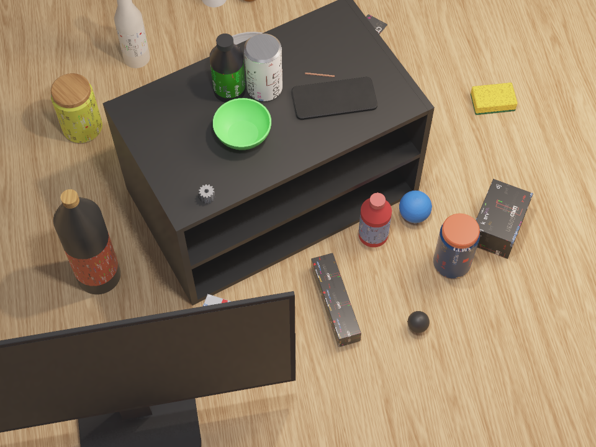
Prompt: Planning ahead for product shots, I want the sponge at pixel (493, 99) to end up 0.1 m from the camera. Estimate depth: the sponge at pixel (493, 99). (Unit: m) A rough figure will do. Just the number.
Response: 2.3

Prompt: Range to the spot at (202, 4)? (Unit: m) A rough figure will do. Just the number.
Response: 2.5

